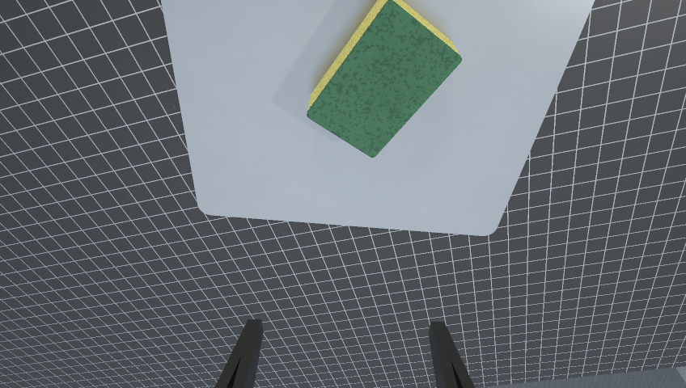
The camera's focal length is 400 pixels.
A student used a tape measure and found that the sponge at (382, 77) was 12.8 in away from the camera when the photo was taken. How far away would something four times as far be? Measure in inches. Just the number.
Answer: 51.2
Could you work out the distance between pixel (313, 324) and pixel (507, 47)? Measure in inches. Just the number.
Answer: 17.9
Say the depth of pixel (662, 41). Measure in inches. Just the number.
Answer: 13.6
